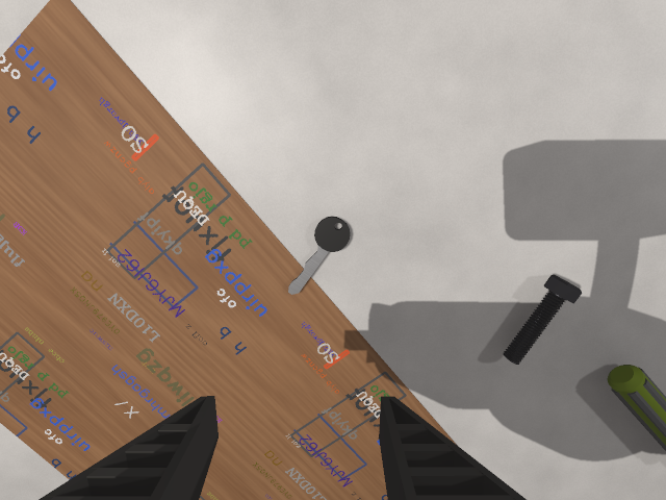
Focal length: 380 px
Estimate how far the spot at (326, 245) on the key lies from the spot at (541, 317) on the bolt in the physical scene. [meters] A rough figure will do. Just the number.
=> 0.12
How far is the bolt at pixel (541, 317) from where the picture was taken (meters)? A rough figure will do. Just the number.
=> 0.2
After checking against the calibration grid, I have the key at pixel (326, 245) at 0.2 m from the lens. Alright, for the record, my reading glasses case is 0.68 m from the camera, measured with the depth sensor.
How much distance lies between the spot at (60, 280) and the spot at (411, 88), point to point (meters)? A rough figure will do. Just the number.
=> 0.21
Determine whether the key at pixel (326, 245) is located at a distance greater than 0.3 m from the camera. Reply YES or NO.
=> NO
